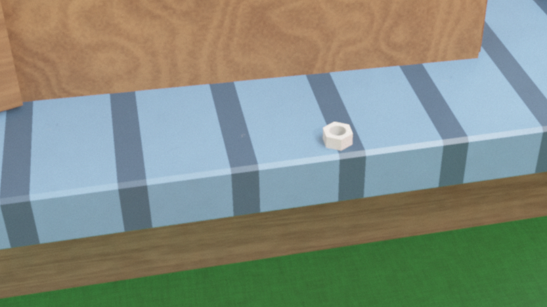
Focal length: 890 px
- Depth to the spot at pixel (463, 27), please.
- Around 47.8 cm.
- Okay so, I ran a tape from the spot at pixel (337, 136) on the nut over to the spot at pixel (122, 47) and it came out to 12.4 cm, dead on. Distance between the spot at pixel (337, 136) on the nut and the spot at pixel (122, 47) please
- 12.4 cm.
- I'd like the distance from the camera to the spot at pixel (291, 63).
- Around 49.1 cm.
